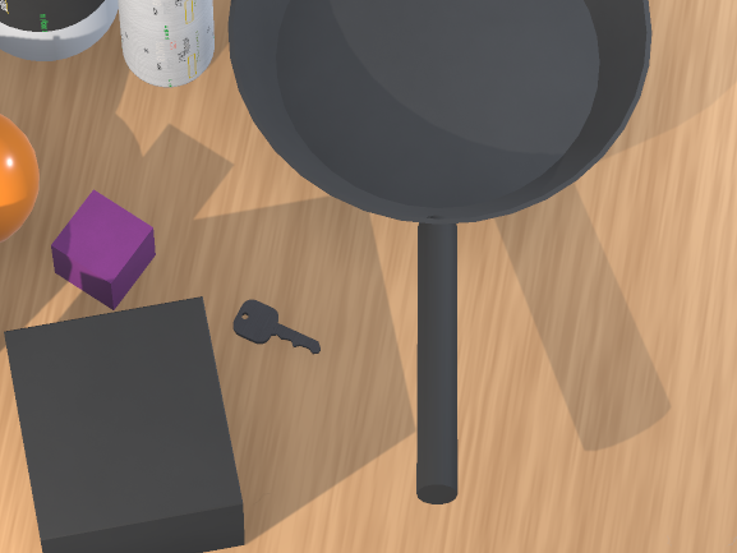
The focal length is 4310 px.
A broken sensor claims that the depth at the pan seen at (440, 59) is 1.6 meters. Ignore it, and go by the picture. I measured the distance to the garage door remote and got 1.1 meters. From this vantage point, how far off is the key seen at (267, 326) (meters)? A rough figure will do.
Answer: About 2.4 meters
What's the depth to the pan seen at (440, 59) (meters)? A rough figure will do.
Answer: About 2.5 meters
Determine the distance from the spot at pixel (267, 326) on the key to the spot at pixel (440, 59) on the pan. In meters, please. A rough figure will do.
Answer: About 0.2 meters
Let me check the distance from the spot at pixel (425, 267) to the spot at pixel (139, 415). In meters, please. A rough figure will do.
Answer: About 0.2 meters
